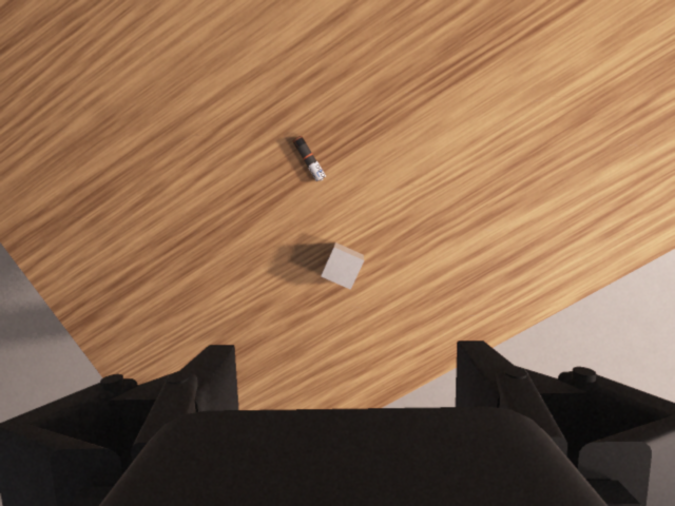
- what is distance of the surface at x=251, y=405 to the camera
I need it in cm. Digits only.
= 42.9
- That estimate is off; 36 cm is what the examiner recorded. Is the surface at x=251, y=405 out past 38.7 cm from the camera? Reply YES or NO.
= NO
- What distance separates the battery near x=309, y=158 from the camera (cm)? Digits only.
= 31.2
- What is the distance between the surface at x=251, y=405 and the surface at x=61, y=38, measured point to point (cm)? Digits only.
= 34.2
